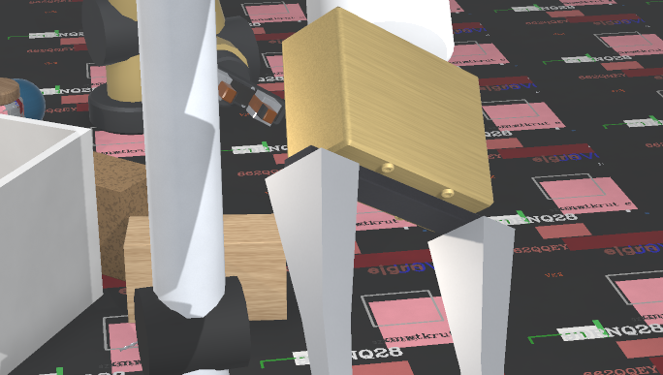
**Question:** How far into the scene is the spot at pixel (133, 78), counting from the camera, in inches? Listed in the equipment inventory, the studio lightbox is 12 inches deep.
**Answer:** 69

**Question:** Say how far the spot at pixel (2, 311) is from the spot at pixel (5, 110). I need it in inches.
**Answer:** 17

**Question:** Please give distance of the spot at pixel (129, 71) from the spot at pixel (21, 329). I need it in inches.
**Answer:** 22

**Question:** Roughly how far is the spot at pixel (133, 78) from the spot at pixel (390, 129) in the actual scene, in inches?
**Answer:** 49

